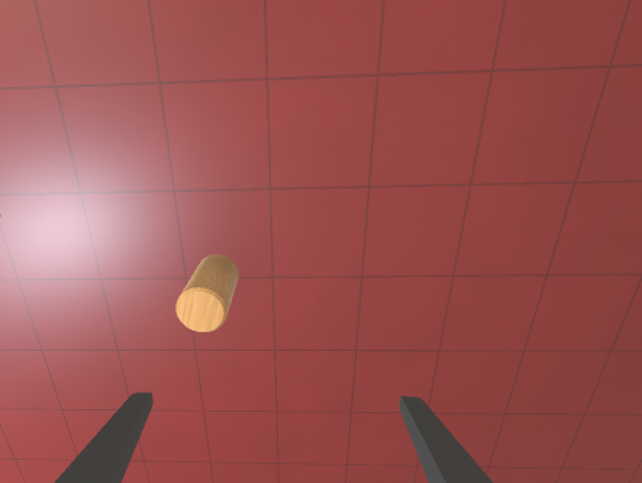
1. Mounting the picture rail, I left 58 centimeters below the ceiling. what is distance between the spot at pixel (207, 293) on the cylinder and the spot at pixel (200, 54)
Approximately 12.1 centimeters.
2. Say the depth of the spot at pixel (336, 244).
Approximately 20.8 centimeters.
